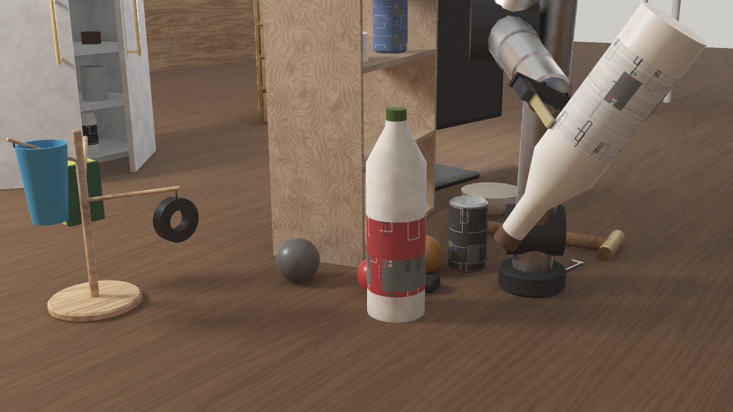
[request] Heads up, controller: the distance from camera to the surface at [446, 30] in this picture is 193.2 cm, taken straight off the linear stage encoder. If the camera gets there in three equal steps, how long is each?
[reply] 64.4 cm
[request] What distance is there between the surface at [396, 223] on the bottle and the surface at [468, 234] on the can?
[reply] 25 cm
